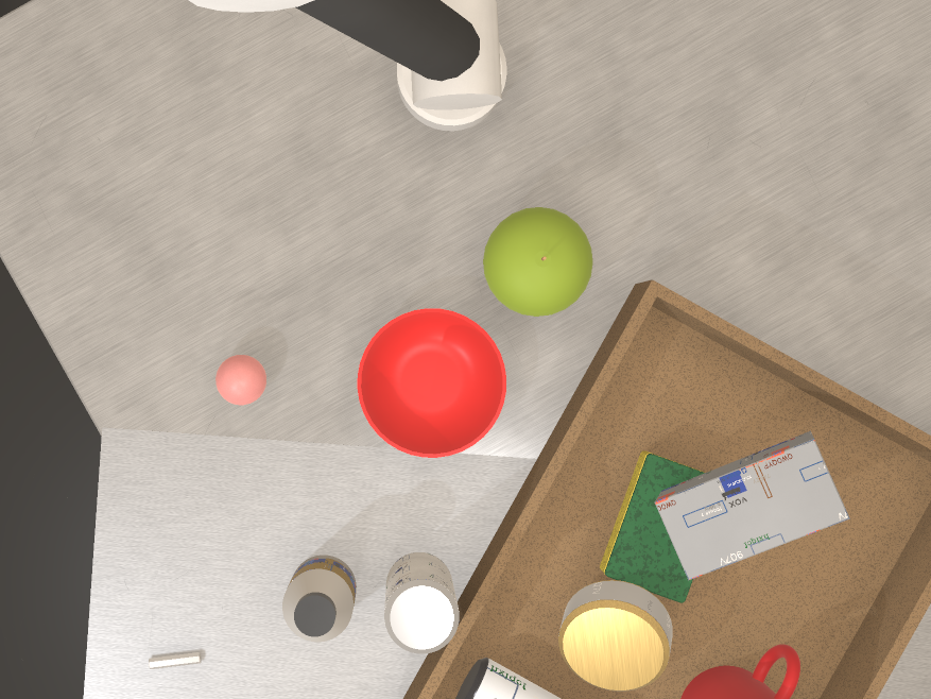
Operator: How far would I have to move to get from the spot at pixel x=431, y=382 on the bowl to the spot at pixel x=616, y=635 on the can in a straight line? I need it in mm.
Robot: 242 millimetres.
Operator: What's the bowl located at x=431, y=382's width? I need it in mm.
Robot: 115 millimetres.
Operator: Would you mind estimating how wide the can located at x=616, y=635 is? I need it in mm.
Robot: 83 millimetres.
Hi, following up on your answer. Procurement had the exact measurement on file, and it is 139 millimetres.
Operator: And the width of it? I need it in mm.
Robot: 139 millimetres.
